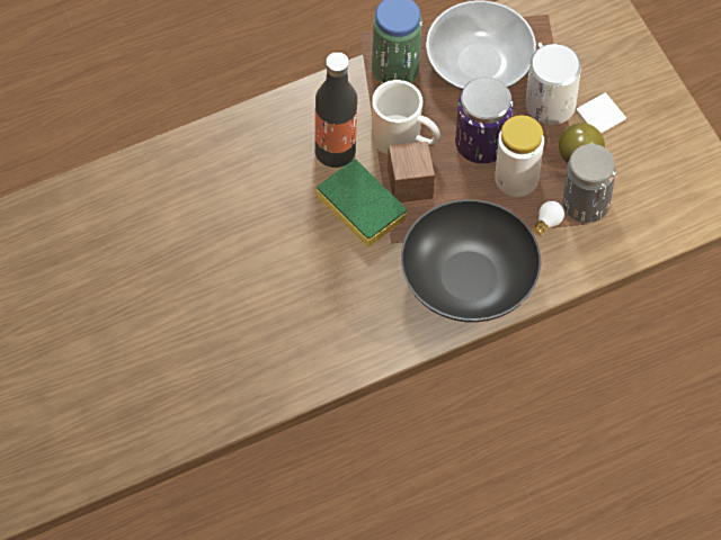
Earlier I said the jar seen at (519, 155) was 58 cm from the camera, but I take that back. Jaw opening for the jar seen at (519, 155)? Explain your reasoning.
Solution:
Depth: about 480.7 cm
Opposite edges: (497, 153), (540, 158)
Size in pixels = sqrt((540 - 497)^2 + (158 - 153)^2) = 43 px
Focal length: about 3390 px
Physical size = depth * size in pixels / focal length = 480.7 * 43 / 3390 = 6.1 cm
